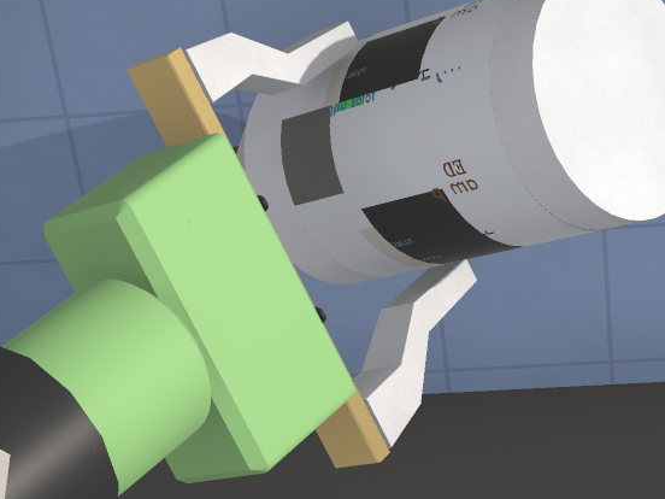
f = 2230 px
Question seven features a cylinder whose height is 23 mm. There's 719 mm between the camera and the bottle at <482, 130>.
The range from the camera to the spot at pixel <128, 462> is 666 mm.
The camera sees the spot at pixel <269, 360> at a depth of 712 mm.
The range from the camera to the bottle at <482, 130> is 719 mm.
